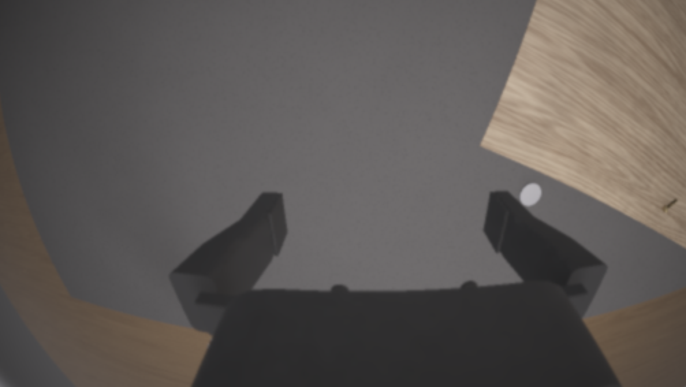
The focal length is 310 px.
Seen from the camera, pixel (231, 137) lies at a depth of 24 cm.
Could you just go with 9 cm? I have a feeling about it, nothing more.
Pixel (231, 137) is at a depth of 24 cm.
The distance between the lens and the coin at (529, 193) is 23 cm.
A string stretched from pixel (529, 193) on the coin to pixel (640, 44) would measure 18 cm.
